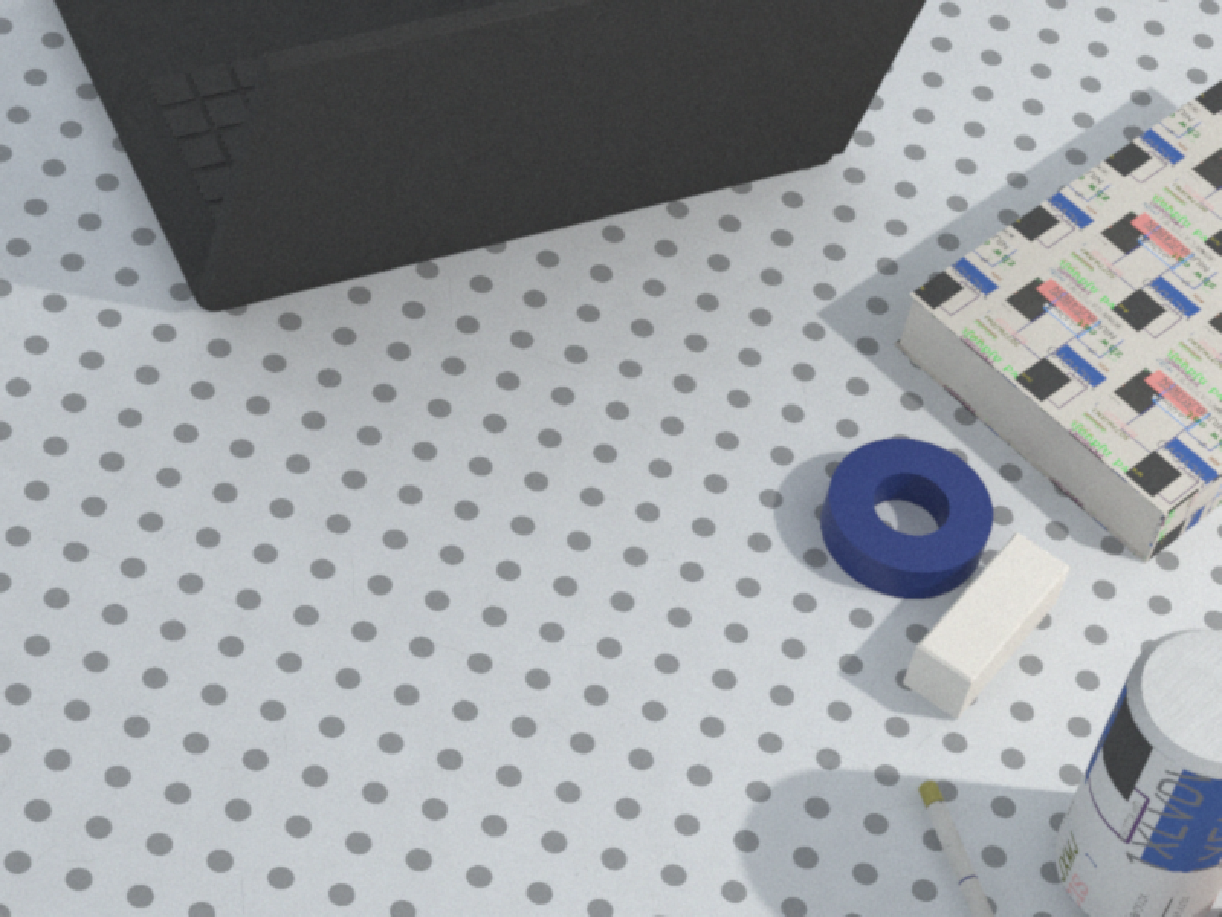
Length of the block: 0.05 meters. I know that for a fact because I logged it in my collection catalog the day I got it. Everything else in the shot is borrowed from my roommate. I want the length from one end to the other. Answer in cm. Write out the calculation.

Physical size = 5.0 cm (as stated)
So the length is 5.0 cm.
